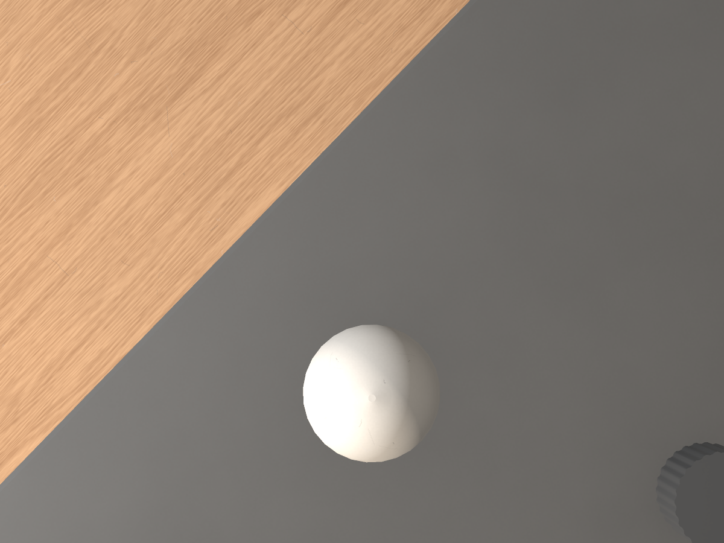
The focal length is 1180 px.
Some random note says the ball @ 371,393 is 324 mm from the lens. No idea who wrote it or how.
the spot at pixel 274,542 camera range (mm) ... 387
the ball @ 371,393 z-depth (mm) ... 346
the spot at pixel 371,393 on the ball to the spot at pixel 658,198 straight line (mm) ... 121
